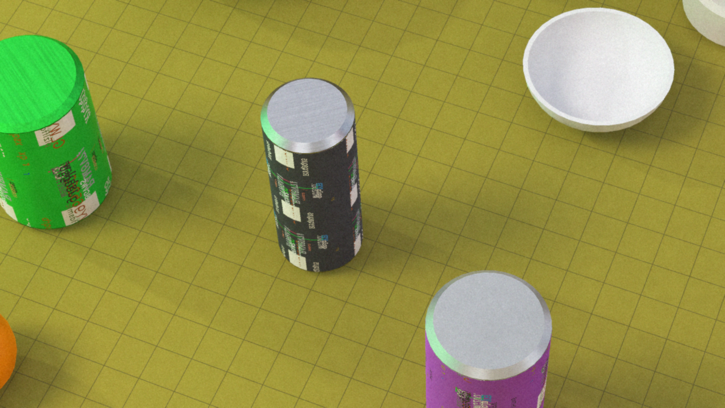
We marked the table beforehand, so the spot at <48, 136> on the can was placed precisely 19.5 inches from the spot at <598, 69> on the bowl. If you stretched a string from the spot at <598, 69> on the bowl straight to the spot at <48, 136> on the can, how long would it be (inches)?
Straight line: 19.5 inches.
